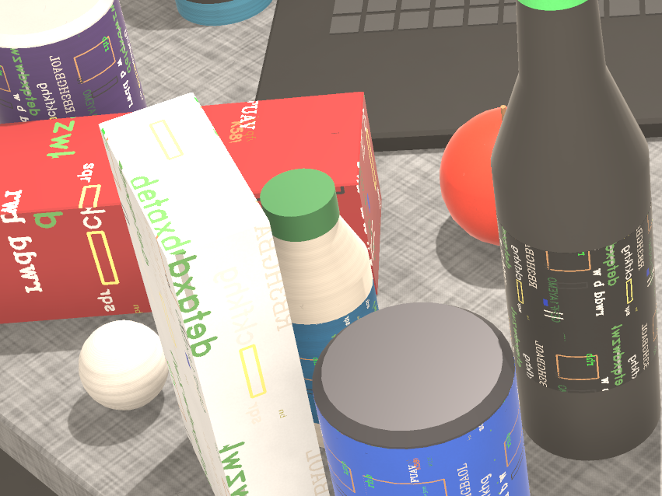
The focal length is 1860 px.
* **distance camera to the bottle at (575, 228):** 69 centimeters
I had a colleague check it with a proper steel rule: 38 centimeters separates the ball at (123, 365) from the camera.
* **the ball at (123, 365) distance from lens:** 38 centimeters
